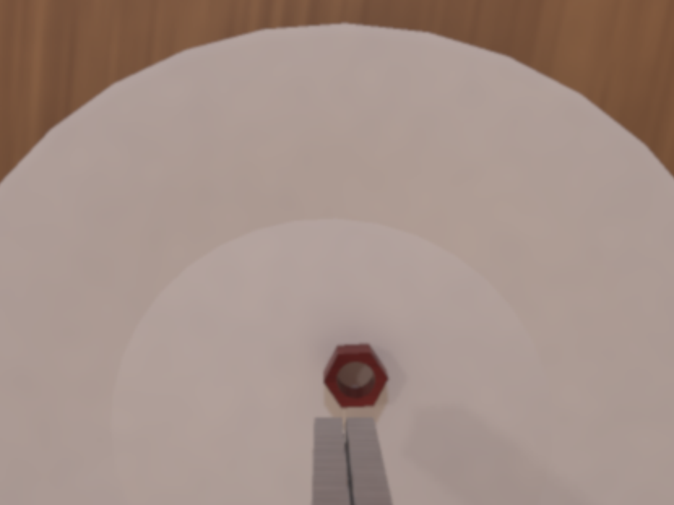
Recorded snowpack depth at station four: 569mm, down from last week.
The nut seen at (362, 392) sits 177mm from the camera.
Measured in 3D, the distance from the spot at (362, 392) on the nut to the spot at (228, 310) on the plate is 45mm.
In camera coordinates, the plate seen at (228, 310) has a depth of 178mm.
